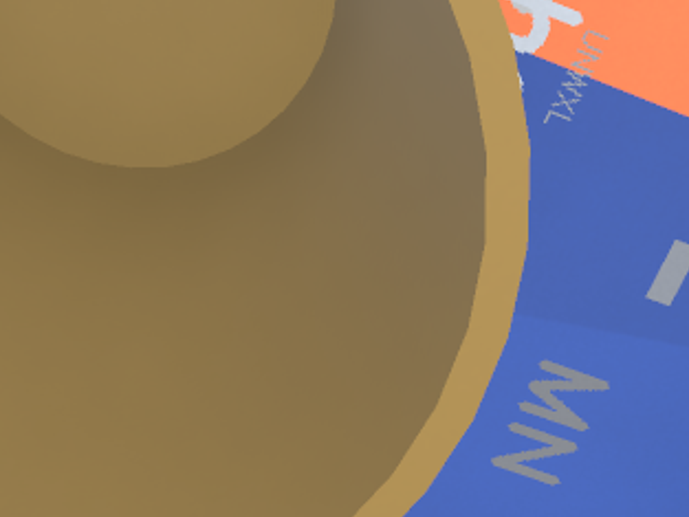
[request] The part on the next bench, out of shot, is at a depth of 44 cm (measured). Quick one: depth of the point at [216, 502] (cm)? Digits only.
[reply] 11.9
